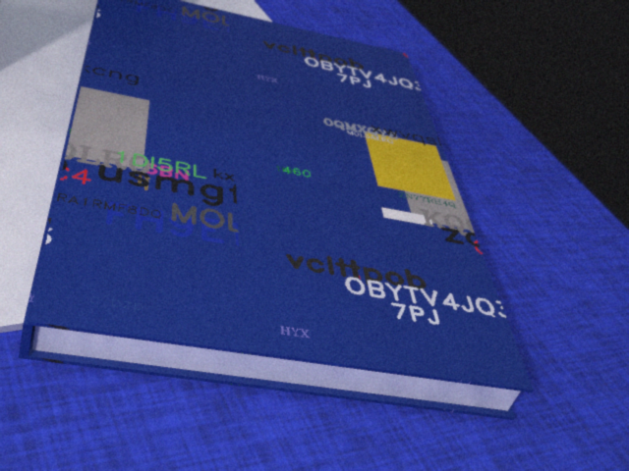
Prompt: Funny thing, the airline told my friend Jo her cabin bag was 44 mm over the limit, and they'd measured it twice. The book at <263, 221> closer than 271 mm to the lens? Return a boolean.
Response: True

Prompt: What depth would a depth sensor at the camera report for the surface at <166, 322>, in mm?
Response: ~193 mm

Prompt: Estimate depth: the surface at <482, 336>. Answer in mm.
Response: ~222 mm

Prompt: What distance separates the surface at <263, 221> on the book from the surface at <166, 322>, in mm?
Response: ~50 mm

